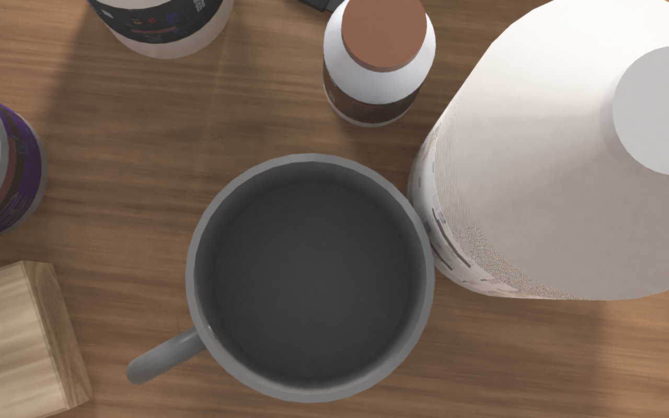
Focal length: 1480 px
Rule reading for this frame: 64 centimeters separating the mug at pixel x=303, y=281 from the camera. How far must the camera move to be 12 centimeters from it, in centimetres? 52 centimeters
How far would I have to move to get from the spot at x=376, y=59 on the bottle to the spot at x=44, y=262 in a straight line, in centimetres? 20.5 centimeters
